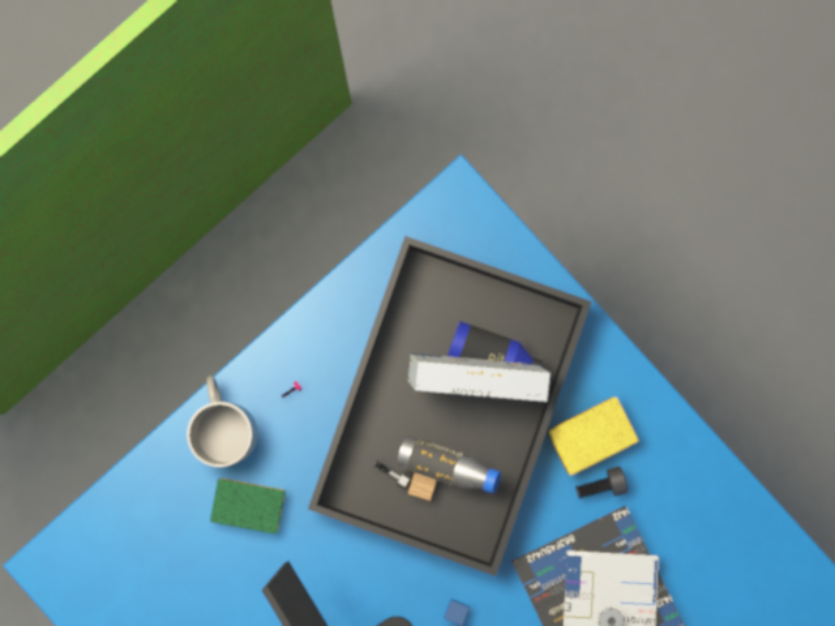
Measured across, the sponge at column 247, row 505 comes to 0.2 feet.
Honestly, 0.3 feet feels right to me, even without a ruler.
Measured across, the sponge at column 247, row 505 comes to 0.2 feet.
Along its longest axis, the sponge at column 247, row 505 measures 0.3 feet.
